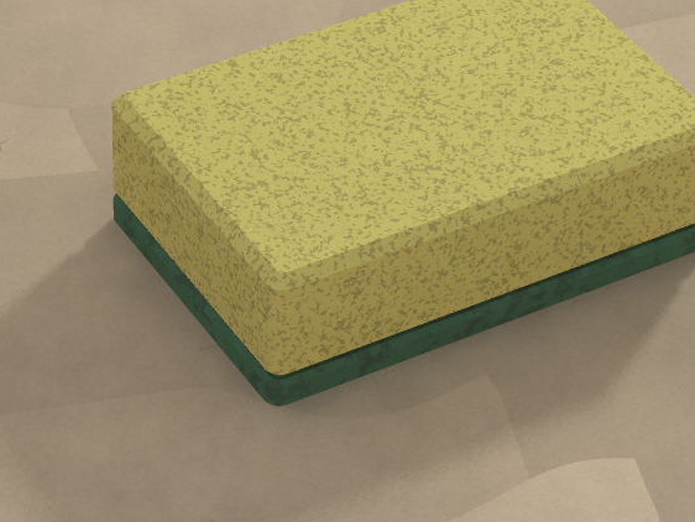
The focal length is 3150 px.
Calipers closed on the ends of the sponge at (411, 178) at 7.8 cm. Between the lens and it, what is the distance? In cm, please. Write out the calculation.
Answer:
Physical span = 7.8 cm (as stated)
Edge pixels: (153, 267), (670, 74)
Span in the image = √((670 - 153)² + (267 - 74)²) = 552 px
Depth = focal length × physical span / span in the image = 3150 × 7.8 / 552 = 44.5 cm
